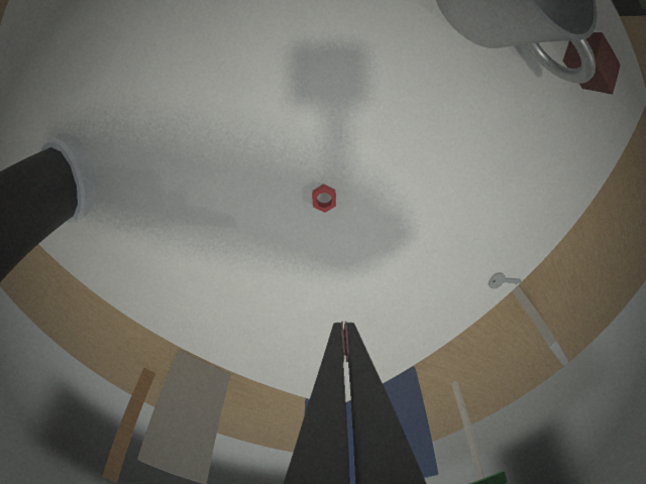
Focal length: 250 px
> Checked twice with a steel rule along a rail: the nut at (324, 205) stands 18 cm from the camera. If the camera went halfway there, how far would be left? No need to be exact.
That comes to 9 cm.
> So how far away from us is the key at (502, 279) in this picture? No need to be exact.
The depth is 22 cm.
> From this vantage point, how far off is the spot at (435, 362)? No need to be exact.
172 cm.
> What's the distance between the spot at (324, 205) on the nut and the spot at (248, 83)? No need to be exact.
Straight line: 10 cm.
